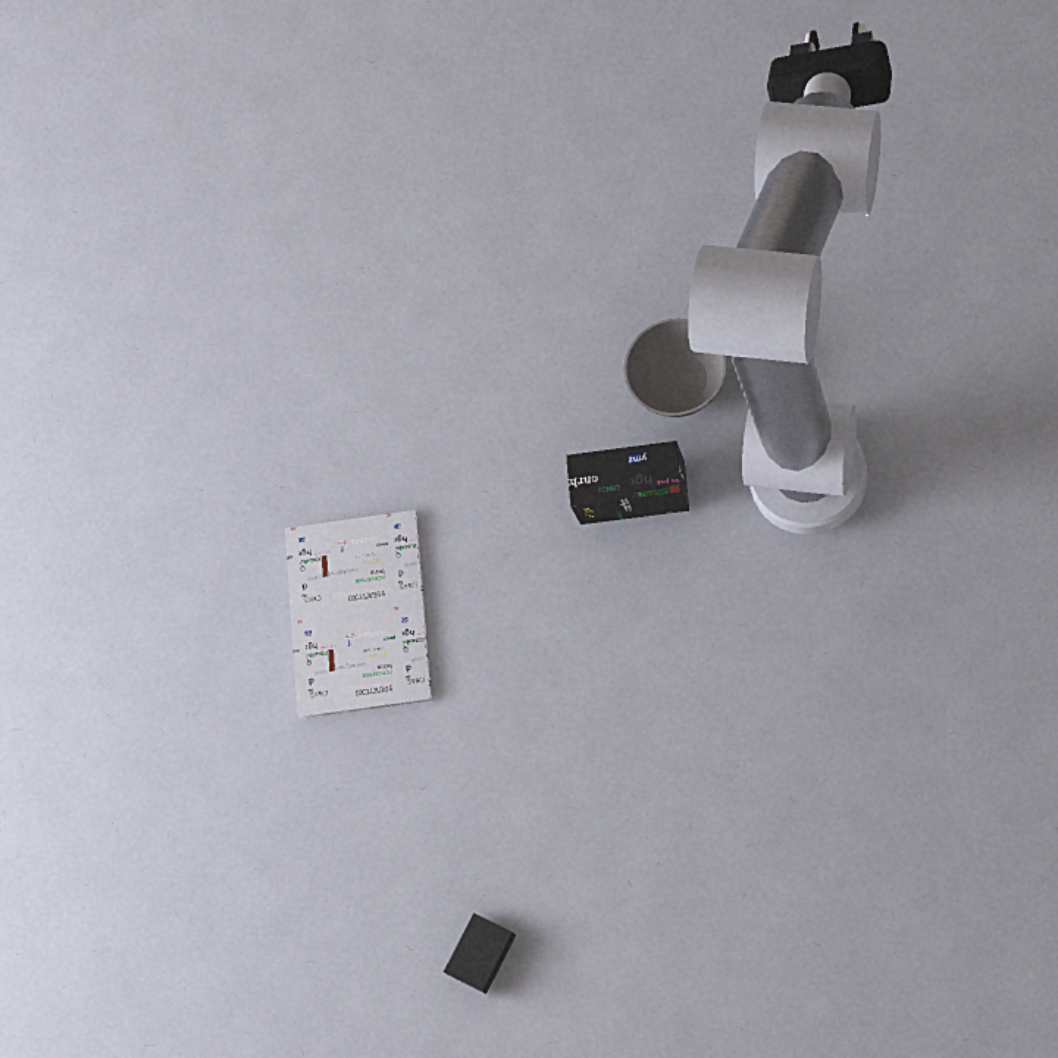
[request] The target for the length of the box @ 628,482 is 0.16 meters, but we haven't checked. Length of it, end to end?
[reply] around 0.13 meters
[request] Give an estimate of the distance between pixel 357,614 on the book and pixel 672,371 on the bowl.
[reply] around 0.46 meters
